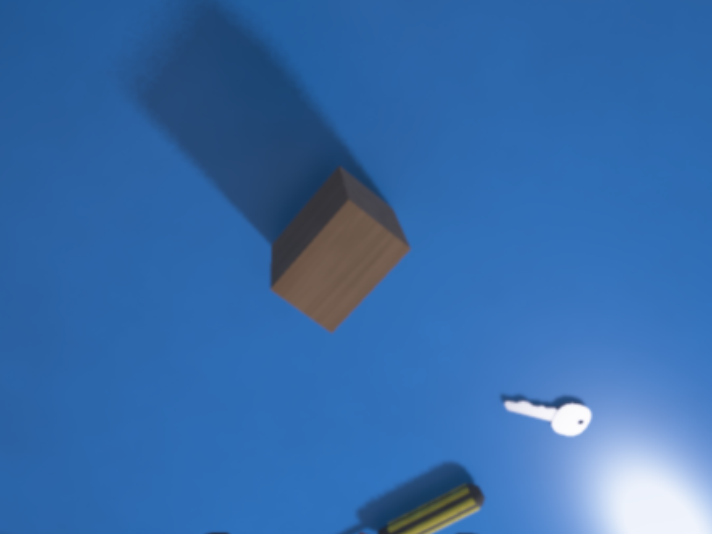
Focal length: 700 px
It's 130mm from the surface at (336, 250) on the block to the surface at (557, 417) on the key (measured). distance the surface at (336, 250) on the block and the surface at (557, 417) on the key 130mm
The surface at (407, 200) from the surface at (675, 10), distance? about 98mm
